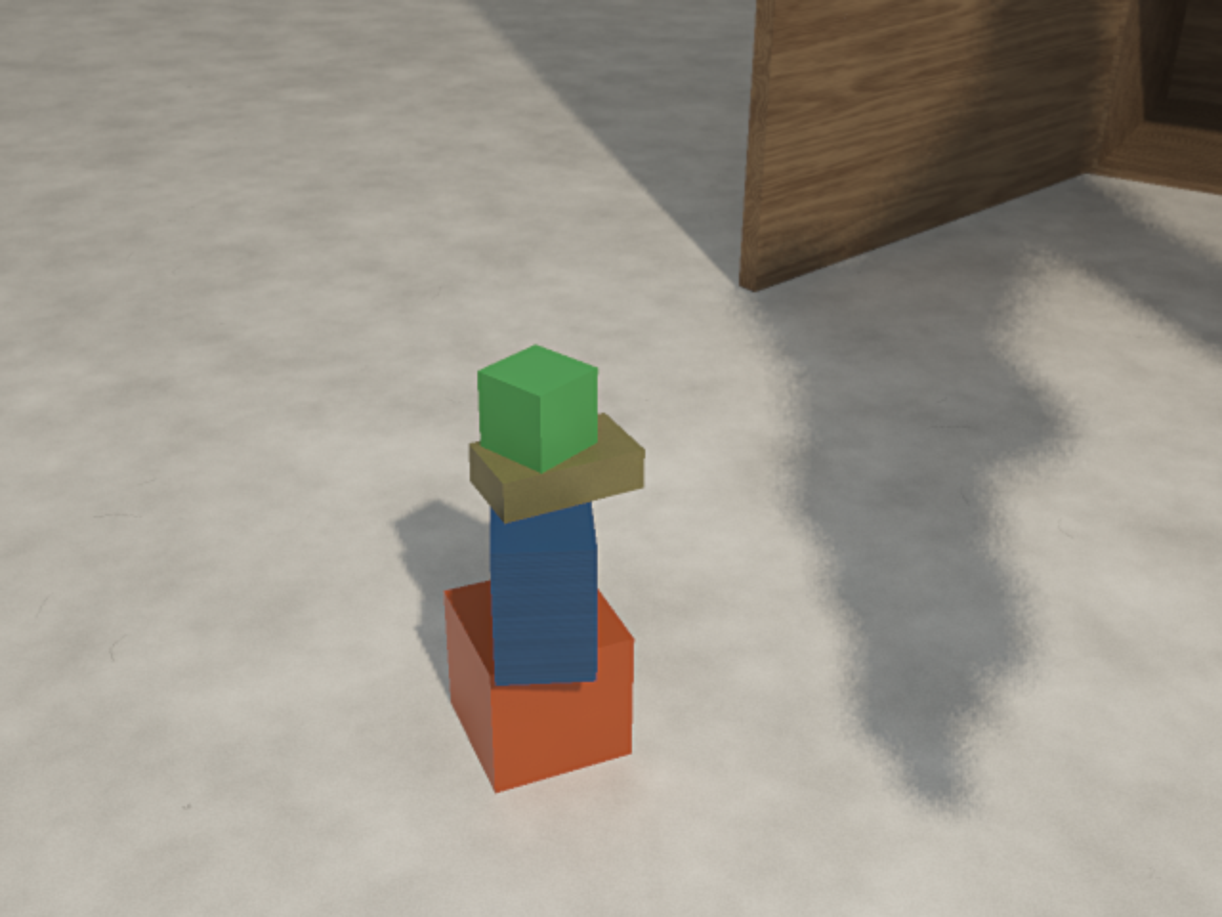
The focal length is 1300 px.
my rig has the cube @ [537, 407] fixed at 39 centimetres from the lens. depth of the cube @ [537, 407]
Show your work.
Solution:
Distance ~ 39.0 cm (given)
No estimate is needed, so the answer is 39.0 cm.
